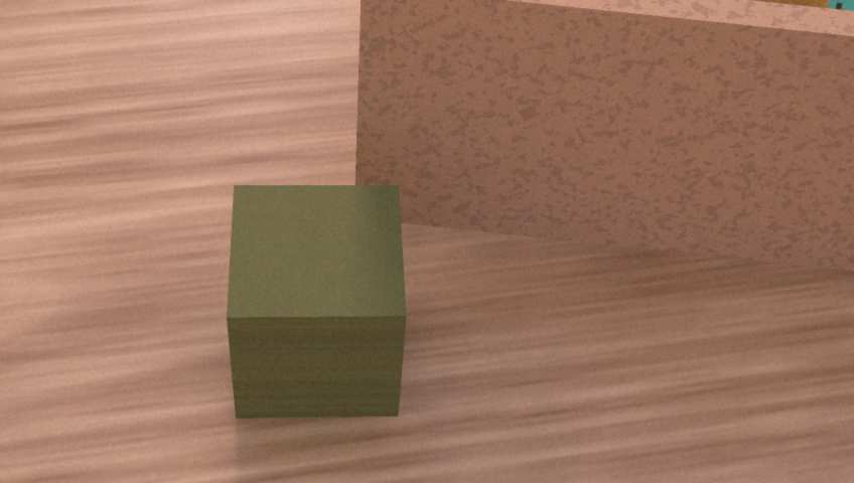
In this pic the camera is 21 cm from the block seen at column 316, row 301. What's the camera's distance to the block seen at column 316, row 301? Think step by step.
Depth = 21.0 cm (from the question)
There's nothing to calculate: the depth is 21.0 cm.
